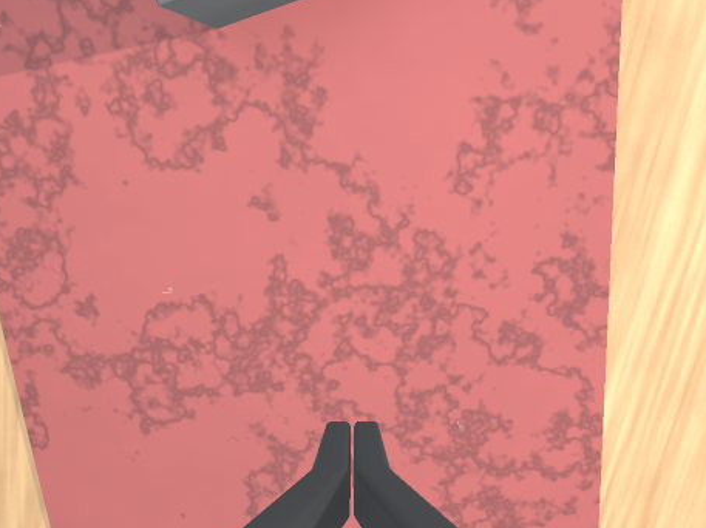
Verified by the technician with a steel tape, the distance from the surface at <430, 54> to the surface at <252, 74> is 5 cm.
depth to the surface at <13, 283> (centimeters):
19
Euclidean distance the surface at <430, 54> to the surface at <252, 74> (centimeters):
5
